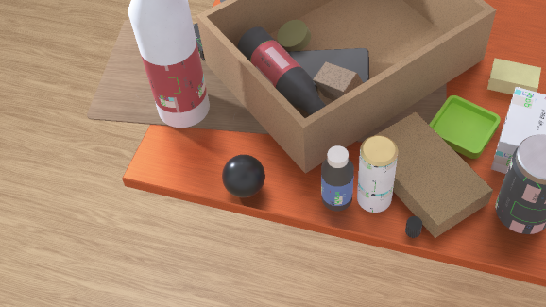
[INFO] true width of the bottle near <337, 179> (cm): 4.5
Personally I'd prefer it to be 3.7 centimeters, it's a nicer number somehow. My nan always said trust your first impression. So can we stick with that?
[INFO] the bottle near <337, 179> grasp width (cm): 4.5
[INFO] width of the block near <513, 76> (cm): 5.5
